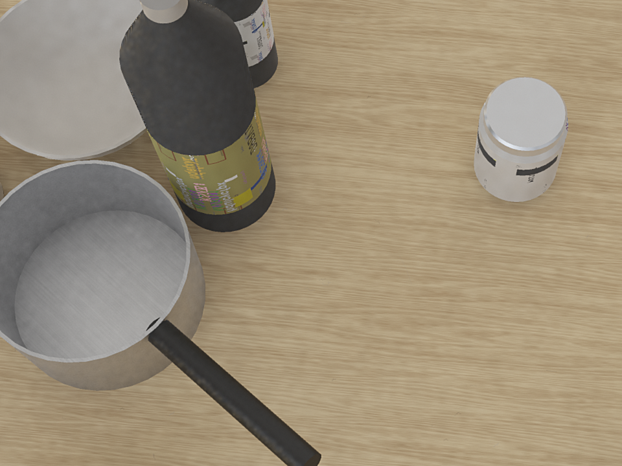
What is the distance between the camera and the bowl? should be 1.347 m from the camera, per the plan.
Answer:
1.1 m.
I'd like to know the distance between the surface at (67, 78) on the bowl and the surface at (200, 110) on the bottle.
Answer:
0.312 m.
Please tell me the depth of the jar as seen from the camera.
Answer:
0.968 m.
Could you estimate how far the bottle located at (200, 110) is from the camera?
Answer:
0.844 m.
